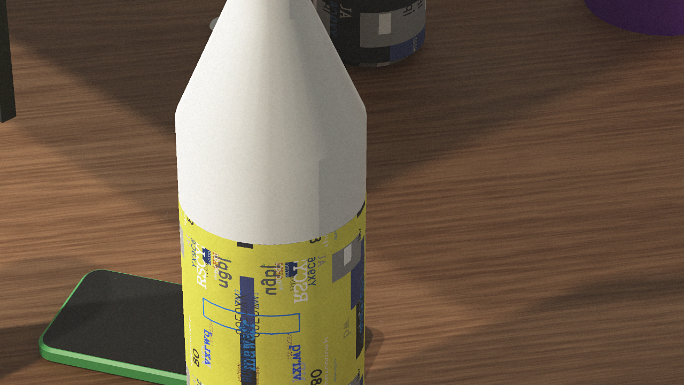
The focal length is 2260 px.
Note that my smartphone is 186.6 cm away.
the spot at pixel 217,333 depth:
91.7 cm.
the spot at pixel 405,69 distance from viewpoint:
129.2 cm.
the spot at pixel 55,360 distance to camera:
106.2 cm.
